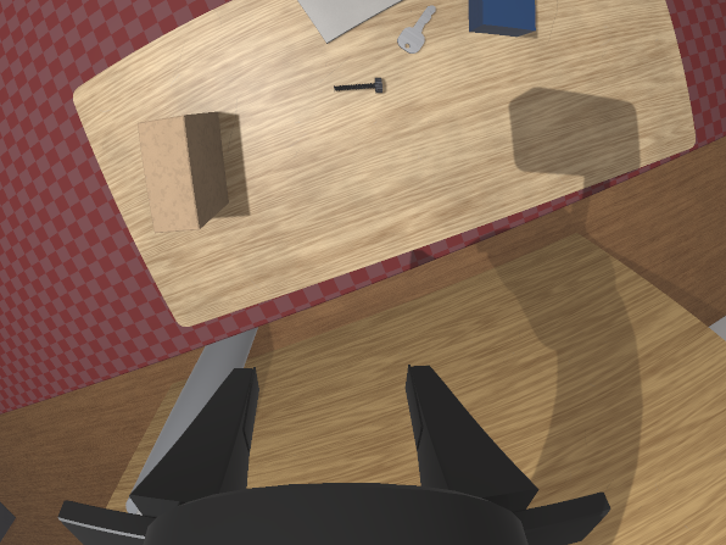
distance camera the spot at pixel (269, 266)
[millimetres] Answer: about 354mm
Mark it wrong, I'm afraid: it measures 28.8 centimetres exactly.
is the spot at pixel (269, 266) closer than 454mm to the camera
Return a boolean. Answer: true
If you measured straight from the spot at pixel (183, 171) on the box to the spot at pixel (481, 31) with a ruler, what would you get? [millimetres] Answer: about 191mm
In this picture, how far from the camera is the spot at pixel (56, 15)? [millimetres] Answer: about 211mm
